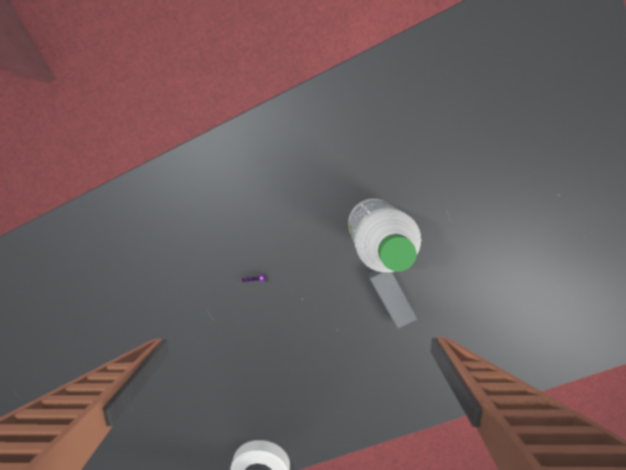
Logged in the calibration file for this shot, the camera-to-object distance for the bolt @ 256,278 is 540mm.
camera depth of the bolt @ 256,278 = 540mm
